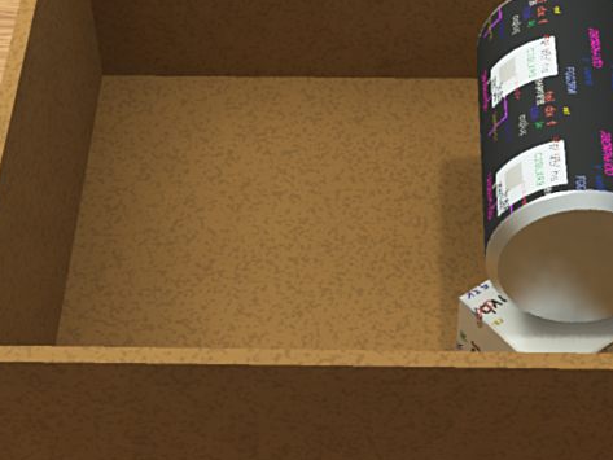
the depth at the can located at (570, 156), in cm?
58.7

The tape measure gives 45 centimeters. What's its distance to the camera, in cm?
45

